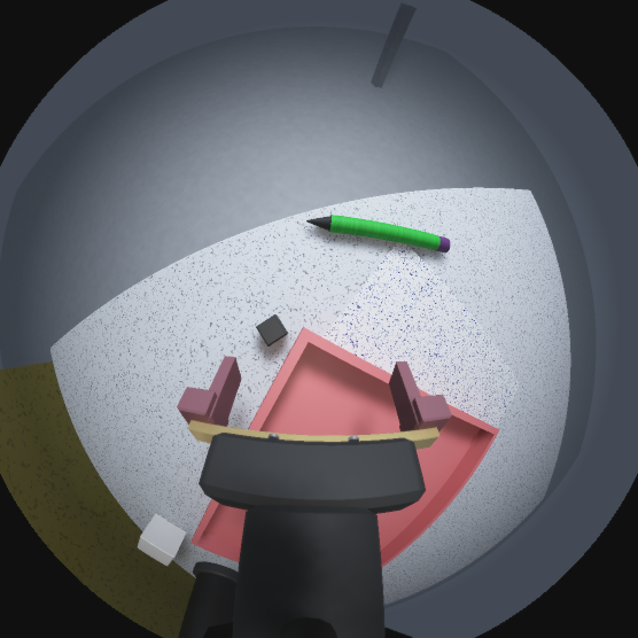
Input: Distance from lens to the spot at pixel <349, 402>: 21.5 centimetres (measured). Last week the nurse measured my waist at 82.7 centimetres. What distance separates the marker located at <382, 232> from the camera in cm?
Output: ~20.9 centimetres.
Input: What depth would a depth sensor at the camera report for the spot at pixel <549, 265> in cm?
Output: ~26.8 centimetres.
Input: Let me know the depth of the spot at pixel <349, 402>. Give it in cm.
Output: 21.5 centimetres.
